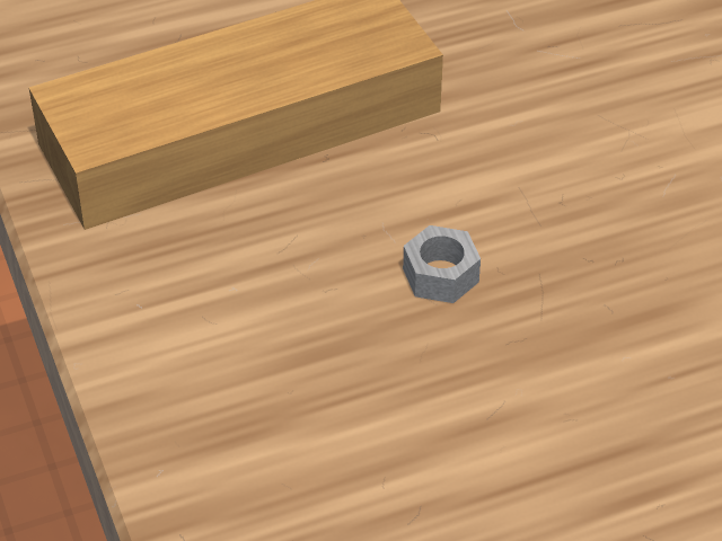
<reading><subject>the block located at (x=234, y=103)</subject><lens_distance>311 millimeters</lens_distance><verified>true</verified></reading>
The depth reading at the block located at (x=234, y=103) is 311 millimeters.
